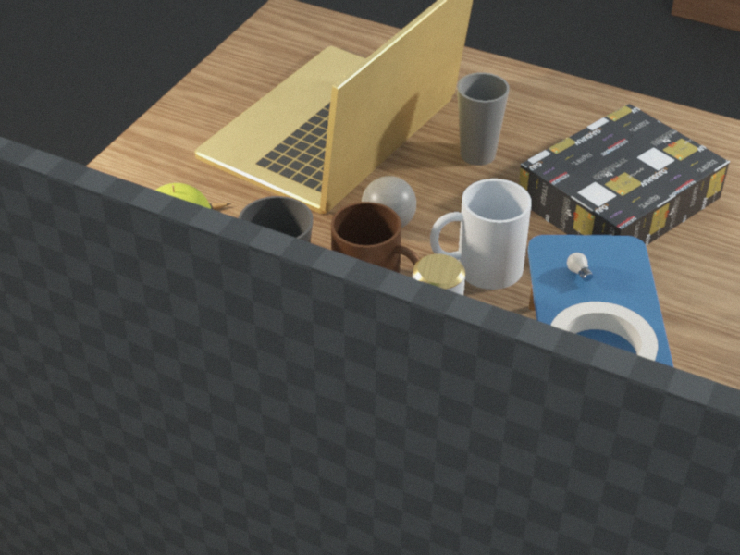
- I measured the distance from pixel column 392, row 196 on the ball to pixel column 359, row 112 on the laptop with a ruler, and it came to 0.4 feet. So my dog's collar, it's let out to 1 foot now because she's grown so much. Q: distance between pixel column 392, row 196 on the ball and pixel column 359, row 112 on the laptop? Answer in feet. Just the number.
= 0.4
